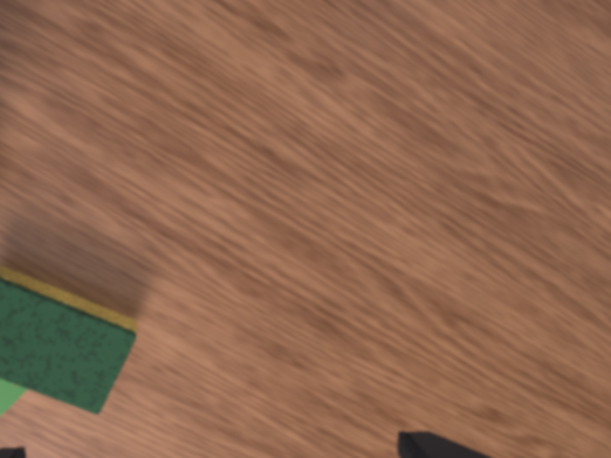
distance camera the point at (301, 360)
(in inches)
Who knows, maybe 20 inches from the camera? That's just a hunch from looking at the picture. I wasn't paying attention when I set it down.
19.8 inches.
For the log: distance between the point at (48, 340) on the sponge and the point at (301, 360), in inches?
6.9 inches.
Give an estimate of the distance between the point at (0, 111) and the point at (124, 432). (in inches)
9.4 inches.
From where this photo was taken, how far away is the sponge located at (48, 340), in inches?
17.1 inches.
